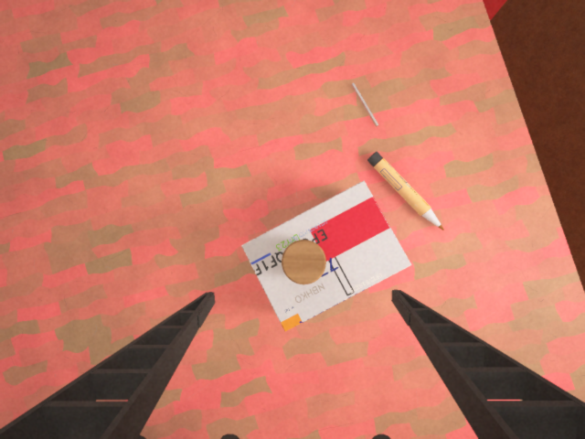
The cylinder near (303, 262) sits 22.5 cm from the camera.
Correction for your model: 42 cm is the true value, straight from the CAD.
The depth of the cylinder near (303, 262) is 42 cm.
